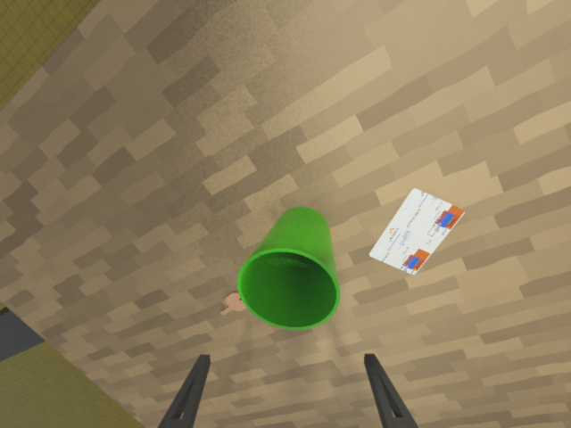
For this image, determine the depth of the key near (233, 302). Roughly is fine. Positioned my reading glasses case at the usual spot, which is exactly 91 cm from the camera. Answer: The distance from the camera to the key near (233, 302) is 39 cm.
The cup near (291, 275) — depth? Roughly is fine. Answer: The cup near (291, 275) has a depth from the camera of 31 cm.
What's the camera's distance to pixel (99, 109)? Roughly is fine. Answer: Measured from the camera, pixel (99, 109) is 30 cm away.
